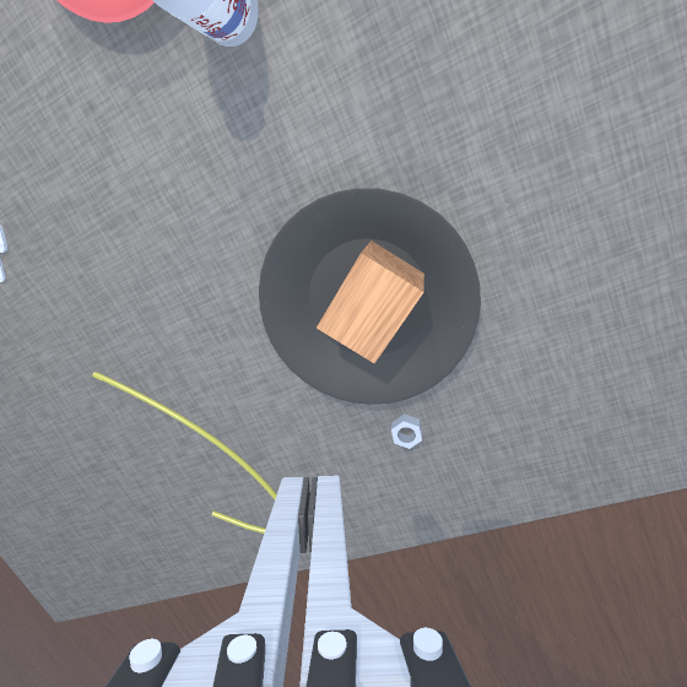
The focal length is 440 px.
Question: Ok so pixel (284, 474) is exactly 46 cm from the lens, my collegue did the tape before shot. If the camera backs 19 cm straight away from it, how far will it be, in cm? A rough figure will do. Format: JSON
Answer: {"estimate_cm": 65}

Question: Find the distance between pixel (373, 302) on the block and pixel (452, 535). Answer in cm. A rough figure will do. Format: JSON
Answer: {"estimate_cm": 28}

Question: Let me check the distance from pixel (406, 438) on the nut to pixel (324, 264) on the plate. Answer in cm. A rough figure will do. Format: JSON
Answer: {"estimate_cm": 18}

